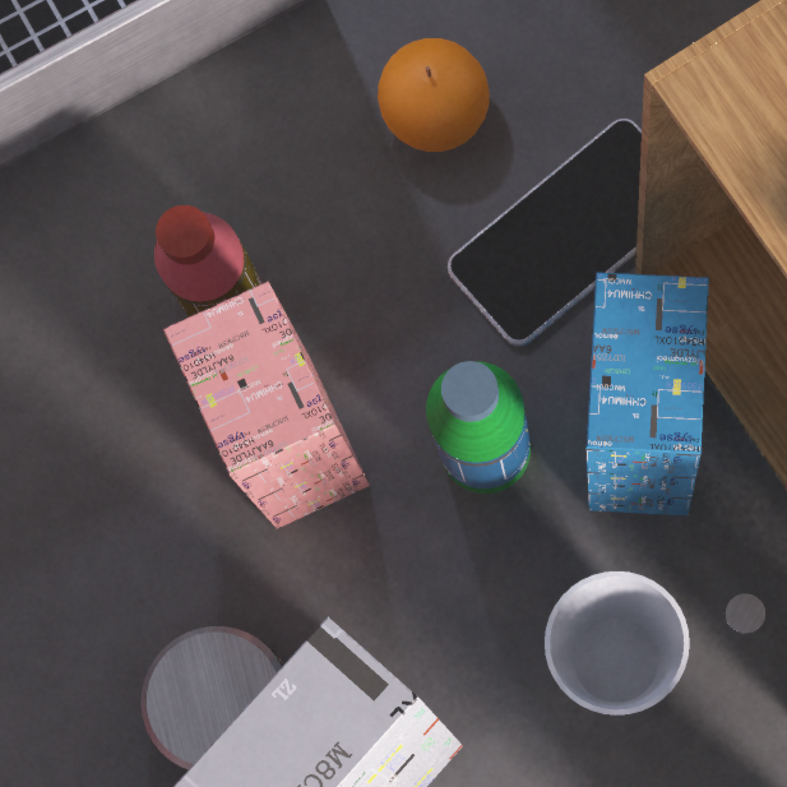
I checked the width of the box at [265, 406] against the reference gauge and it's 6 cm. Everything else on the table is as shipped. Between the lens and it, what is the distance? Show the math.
Real size = 6.0 cm (from the question)
Edge pixels: (211, 433), (321, 381)
Size in pixels = sqrt((321 - 211)^2 + (433 - 381)^2) = 122 px
Focal length: about 2050 px
Distance from the camera = focal length * real size / size in pixels = 2050 * 6.0 / 122 = 100.8 cm
